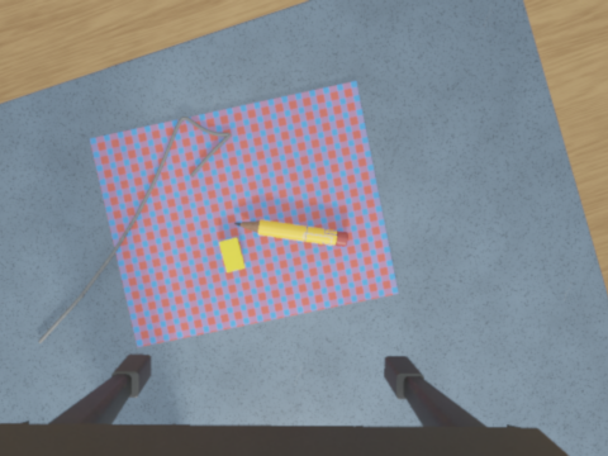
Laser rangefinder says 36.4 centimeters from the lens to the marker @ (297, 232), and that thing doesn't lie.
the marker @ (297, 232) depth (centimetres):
36.4
